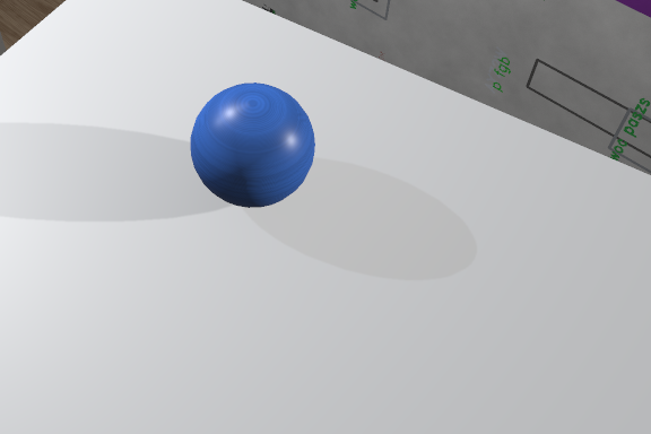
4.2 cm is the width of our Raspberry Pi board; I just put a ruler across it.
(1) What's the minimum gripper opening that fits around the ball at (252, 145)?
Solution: Edge to edge, the ball at (252, 145) spans 3.8 cm.
